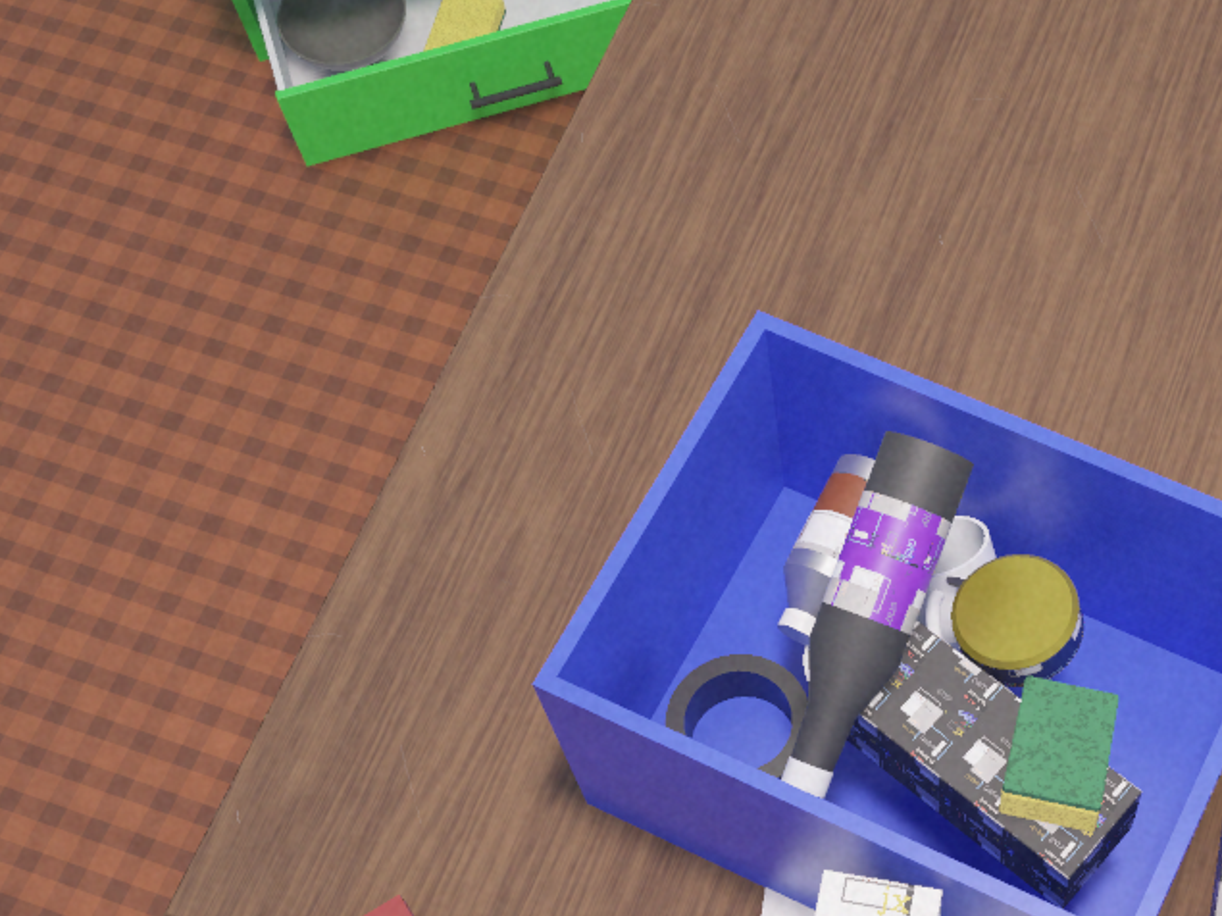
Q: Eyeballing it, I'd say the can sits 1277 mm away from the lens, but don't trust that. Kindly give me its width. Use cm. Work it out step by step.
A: Distance from the camera ≈ 125.8 cm
Endpoints: (955, 637), (1079, 602)
Span in the image = √((1079 − 955)² + (637 − 602)²) = 129 px
Focal length ≈ 1930 px
Real span = distance from the camera × span in the image ÷ focal length = 125.8 × 129 ÷ 1930 = 8.4 cm
